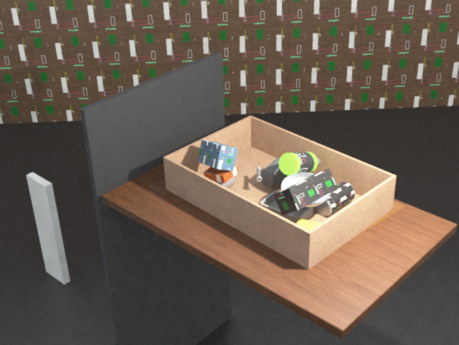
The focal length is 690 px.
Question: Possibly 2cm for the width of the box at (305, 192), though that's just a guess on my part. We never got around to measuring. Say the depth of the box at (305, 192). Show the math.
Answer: Physical size ~ 6.4 cm
Endpoints: (300, 181), (311, 202)
Apparent size = sqrt((311 - 300)**2 + (202 - 181)**2) = 24 px
Distance from the camera = focal length * physical size / apparent size = 690 * 6.4 / 24 = 184.0 cm
